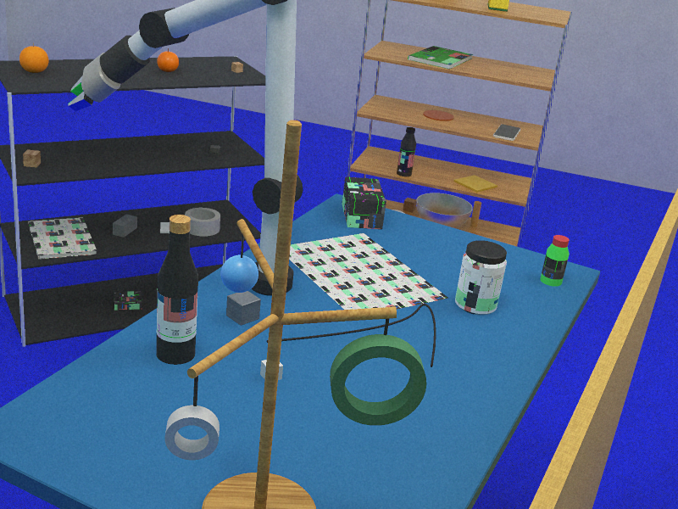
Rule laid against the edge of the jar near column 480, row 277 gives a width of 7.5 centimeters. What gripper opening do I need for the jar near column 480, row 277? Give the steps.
Actual span = 7.5 cm (as stated)
So the width is 7.5 cm.
